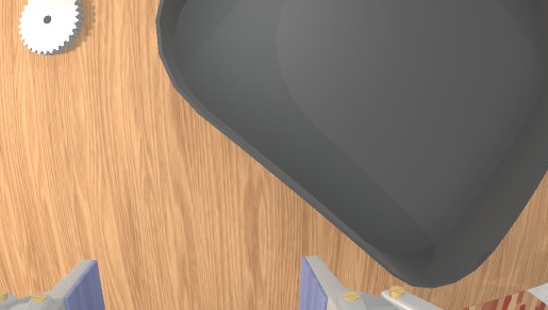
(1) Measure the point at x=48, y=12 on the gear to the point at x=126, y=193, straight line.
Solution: about 150 mm
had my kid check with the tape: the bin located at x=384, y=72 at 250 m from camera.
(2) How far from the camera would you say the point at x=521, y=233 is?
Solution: about 300 mm
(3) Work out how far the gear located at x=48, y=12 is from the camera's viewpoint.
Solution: about 207 mm
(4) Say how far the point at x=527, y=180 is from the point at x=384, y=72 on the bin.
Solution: about 146 mm
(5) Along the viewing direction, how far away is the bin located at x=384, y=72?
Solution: Roughly 253 mm. The 250 m figure must have the wrong number or unit.
